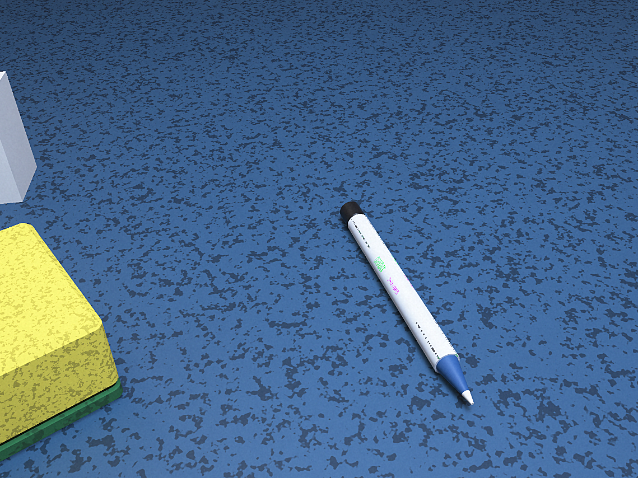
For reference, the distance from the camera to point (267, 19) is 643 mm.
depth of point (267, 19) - 643 mm
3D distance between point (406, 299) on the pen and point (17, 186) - 243 mm
